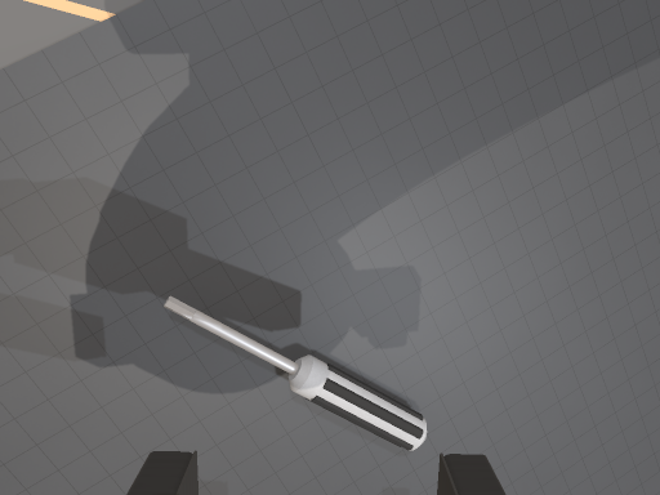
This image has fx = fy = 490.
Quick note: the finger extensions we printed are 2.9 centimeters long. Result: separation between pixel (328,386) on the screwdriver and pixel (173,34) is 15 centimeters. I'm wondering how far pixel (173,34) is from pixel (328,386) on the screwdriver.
15 centimeters.

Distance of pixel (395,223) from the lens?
21.8 centimeters.

